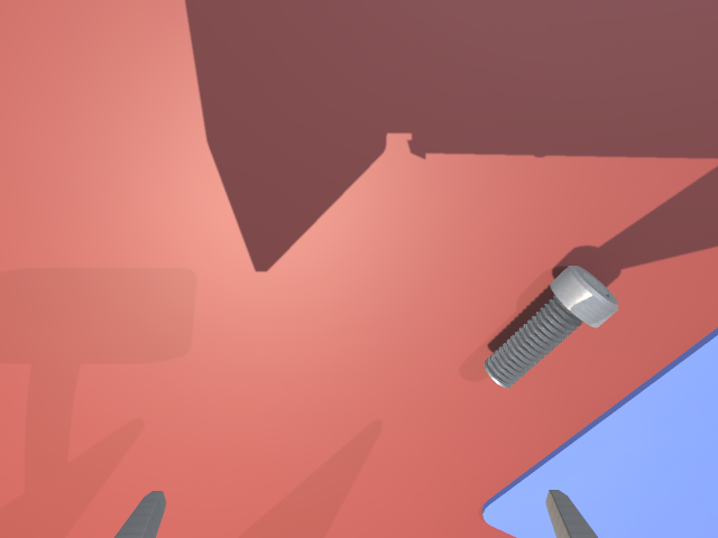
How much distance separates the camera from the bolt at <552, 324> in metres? Close to 0.151 m.
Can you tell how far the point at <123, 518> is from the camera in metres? I'd say 0.229 m.
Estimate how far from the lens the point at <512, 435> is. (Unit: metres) Around 0.195 m.
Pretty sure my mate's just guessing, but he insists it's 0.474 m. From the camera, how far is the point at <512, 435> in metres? Depth: 0.195 m.
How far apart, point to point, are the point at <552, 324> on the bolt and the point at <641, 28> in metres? Close to 0.082 m.
